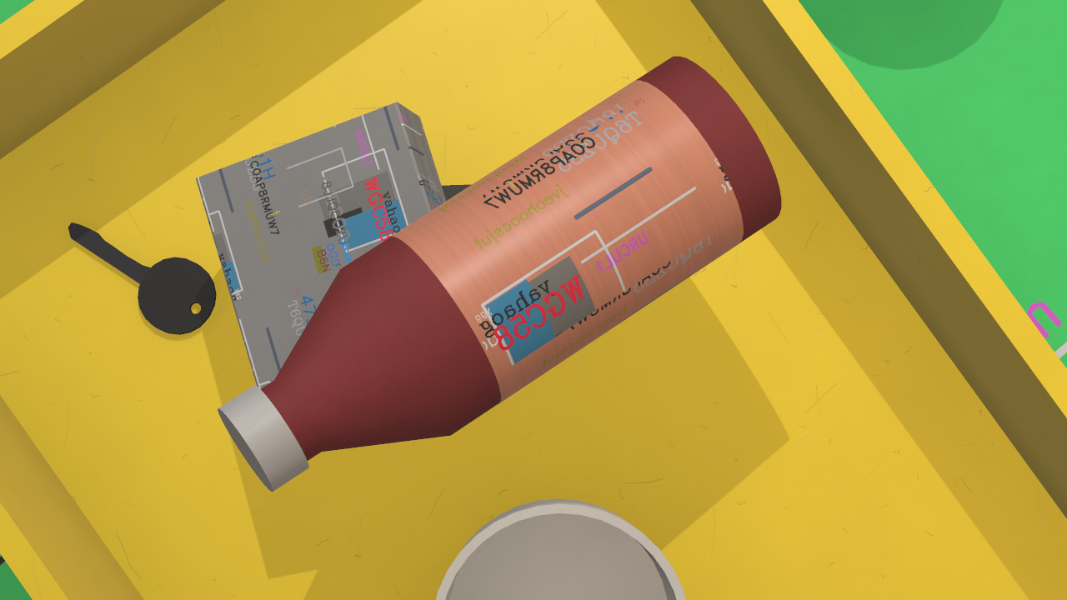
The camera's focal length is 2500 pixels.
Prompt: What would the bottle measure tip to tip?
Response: 18.3cm

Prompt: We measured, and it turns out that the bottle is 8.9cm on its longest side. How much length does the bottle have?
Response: 8.9cm

